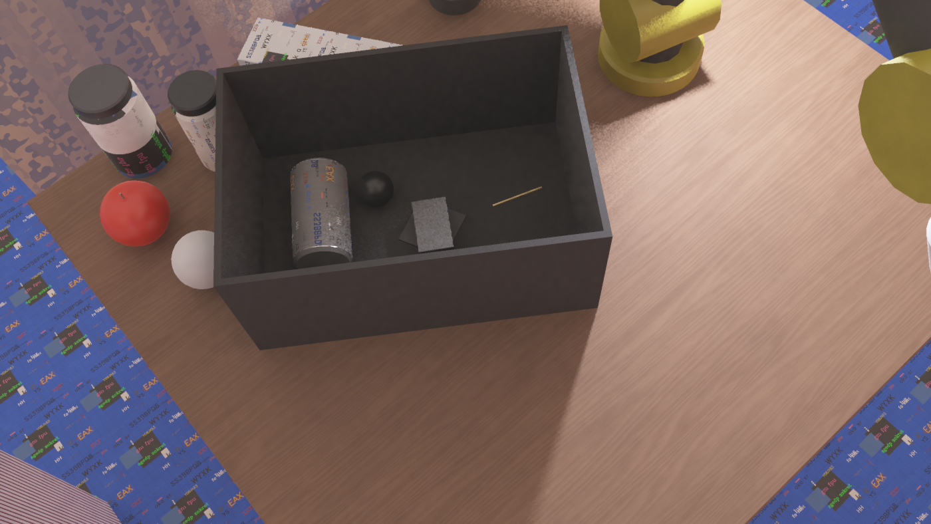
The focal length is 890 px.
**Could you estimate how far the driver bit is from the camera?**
105.5 cm

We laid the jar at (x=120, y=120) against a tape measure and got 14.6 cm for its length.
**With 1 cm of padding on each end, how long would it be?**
16.6 cm

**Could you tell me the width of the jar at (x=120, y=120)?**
7.2 cm

